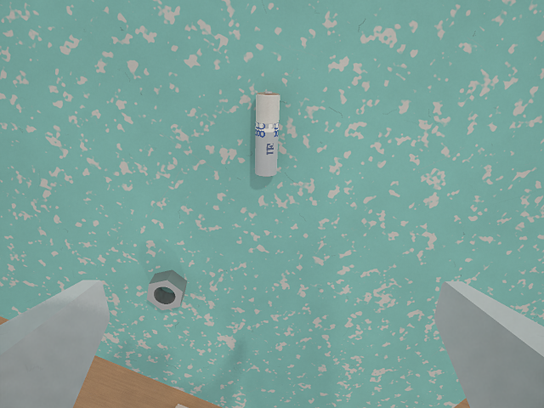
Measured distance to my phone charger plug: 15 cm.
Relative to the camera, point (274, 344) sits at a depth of 29.5 cm.
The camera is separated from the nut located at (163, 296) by 27.1 cm.
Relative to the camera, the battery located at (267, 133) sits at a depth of 20.7 cm.
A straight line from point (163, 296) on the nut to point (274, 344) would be 10.3 cm long.
